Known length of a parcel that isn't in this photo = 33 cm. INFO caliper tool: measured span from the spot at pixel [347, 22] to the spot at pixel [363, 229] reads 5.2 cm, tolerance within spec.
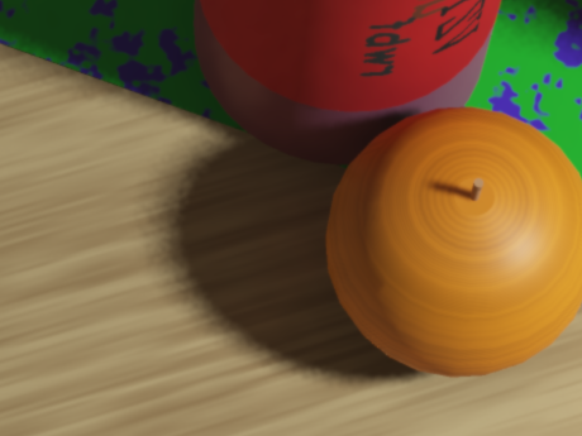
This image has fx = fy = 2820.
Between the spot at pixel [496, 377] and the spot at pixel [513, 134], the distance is 7 cm.
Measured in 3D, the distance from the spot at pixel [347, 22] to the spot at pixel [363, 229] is 5.2 cm.
